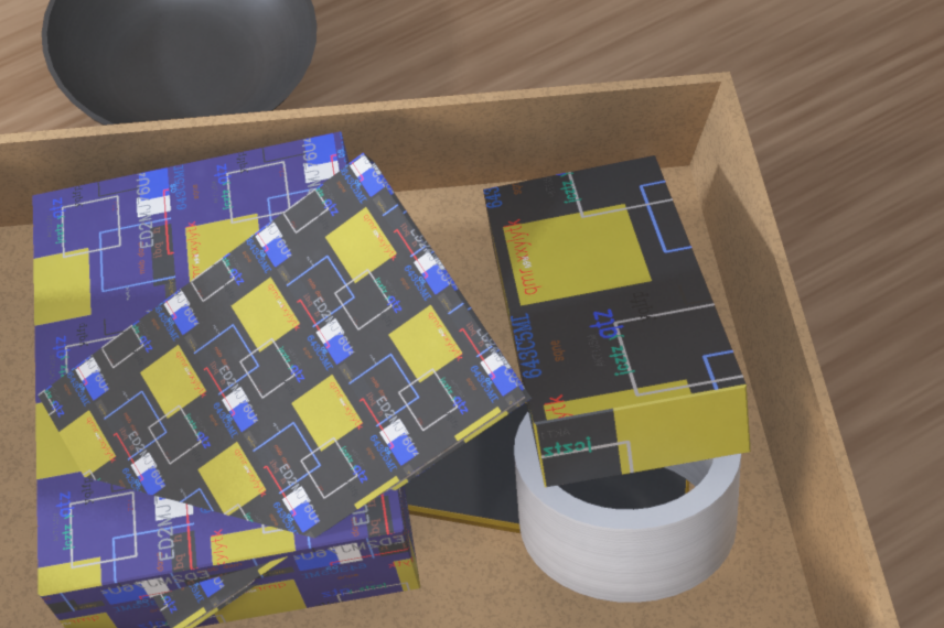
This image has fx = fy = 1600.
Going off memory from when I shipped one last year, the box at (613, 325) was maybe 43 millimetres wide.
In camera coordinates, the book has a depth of 669 millimetres.
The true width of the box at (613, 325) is 88 millimetres.
